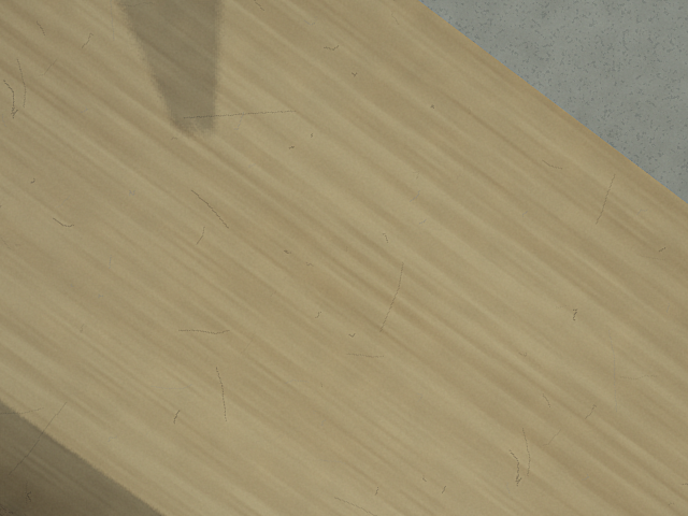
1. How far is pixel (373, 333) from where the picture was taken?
Estimated at 165 millimetres.
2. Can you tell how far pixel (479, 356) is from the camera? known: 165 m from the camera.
Roughly 165 millimetres. The 165 m figure must have the wrong number or unit.
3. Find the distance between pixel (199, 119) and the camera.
Maybe 162 millimetres.
